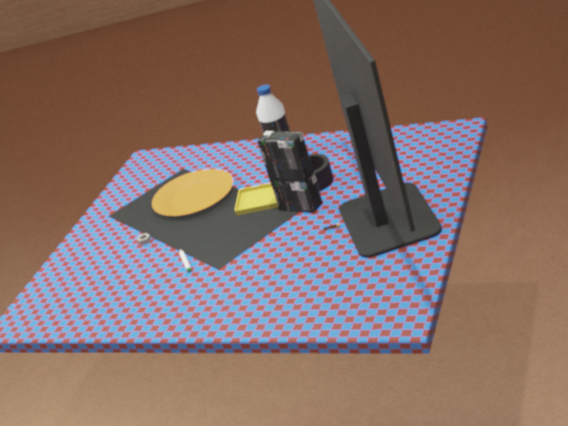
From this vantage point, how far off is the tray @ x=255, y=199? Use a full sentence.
The distance between the lens and the tray @ x=255, y=199 is 2.11m.
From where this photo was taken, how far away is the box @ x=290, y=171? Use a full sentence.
The box @ x=290, y=171 is at a depth of 1.96m.
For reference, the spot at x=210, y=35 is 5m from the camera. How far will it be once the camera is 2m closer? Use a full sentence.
It works out to 3m.
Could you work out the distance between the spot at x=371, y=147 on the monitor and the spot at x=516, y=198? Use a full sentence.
The straight-line distance between the spot at x=371, y=147 on the monitor and the spot at x=516, y=198 is 1.31m.
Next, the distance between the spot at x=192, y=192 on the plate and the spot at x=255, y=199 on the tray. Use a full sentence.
The direct distance between the spot at x=192, y=192 on the plate and the spot at x=255, y=199 on the tray works out to 0.18m.
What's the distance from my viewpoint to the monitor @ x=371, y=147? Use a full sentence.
The depth of the monitor @ x=371, y=147 is 1.76m.
